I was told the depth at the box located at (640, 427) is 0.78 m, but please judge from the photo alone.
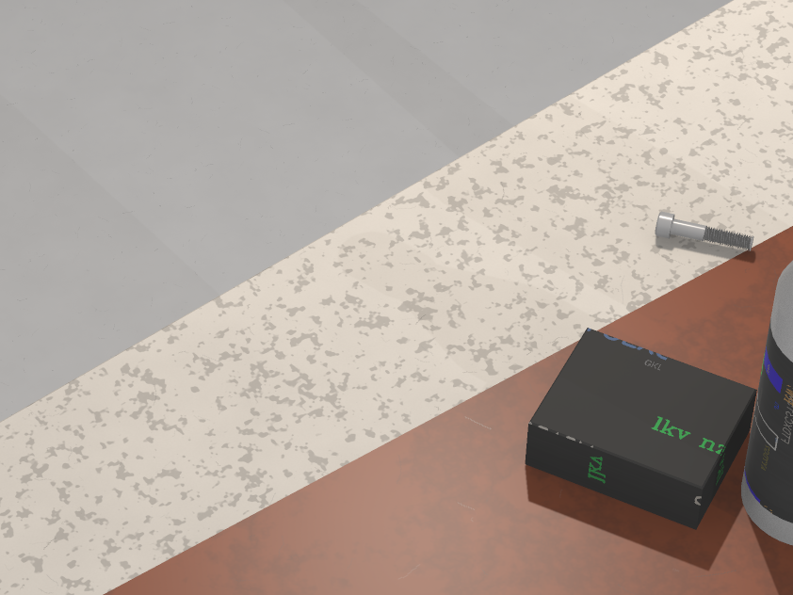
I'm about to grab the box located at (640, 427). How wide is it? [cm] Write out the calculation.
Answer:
Depth ~ 126.0 cm
Edges: (549, 391), (731, 461)
Size in pixels = sqrt((731 - 549)**2 + (461 - 391)**2) = 195 px
Focal length ~ 2790 px
Actual size = depth * size in pixels / focal length = 126.0 * 195 / 2790 = 8.8 cm
